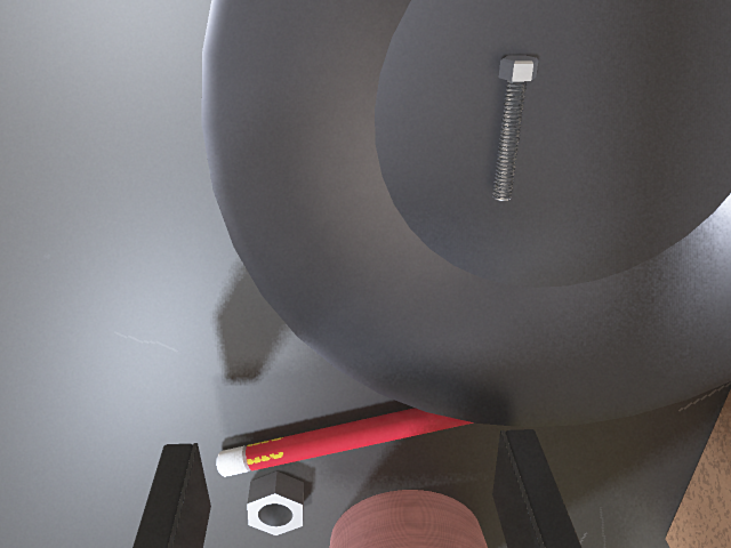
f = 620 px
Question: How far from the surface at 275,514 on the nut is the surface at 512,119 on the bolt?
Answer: 13.3 cm

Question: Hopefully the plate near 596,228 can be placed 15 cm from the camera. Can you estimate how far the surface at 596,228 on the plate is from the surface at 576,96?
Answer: 3.1 cm

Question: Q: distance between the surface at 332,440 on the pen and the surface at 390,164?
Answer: 7.9 cm

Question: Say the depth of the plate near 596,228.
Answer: 14.1 cm

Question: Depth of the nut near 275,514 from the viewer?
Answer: 18.6 cm

